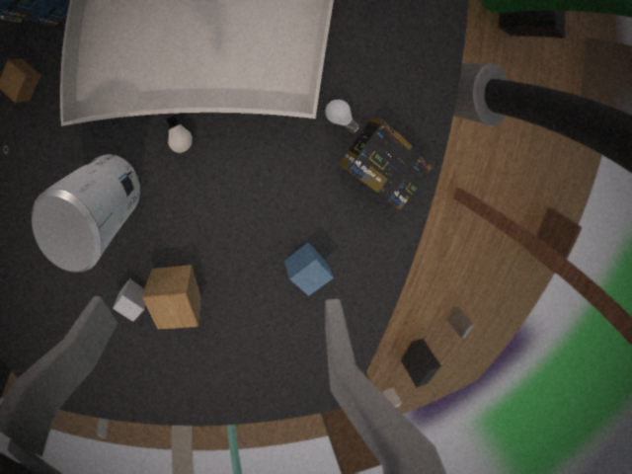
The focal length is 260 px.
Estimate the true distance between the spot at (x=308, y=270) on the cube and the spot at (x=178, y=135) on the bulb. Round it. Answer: 20 centimetres.
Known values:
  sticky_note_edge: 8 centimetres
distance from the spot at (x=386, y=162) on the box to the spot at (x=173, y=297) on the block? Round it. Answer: 27 centimetres.
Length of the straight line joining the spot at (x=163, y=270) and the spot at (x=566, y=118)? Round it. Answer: 48 centimetres.
